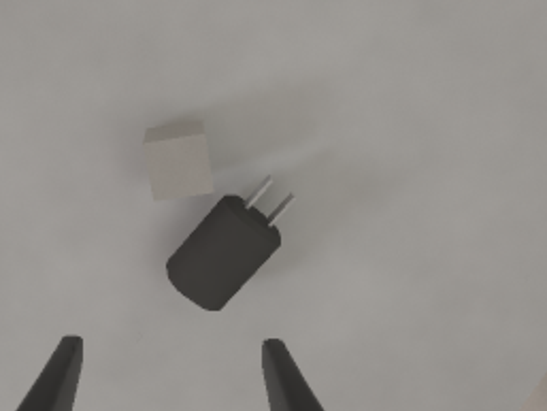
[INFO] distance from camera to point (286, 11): 234 millimetres
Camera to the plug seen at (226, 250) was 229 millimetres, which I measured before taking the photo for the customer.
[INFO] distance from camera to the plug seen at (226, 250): 229 millimetres
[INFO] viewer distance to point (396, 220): 263 millimetres
